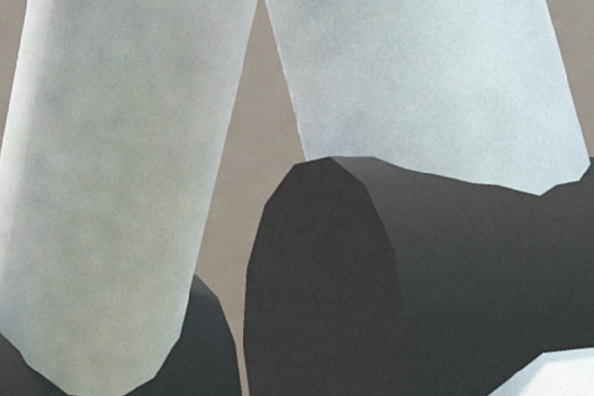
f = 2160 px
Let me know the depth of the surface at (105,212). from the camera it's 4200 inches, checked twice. It looks closer to 22.5 inches, so I'd double-check that 4200 inches.
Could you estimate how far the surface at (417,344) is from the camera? ~16.8 inches
